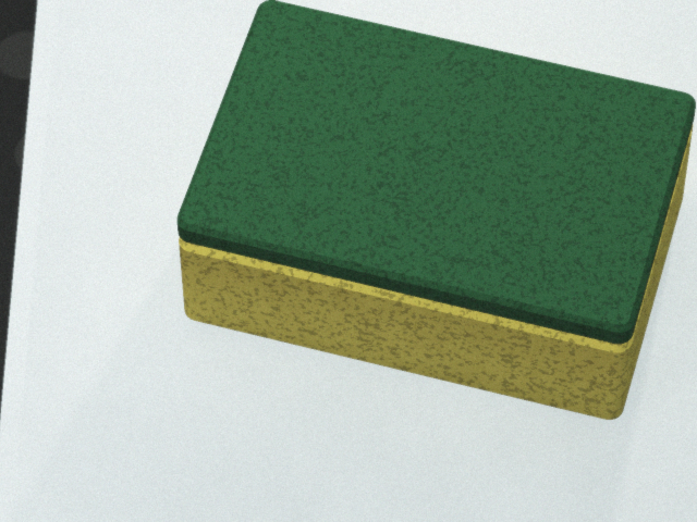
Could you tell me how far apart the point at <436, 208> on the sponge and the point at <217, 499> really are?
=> 6.9 centimetres
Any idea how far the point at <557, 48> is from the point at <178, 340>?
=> 10.5 centimetres
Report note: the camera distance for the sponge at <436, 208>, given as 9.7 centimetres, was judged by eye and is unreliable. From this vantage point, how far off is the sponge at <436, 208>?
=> 61.2 centimetres
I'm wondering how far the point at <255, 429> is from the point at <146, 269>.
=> 4.3 centimetres
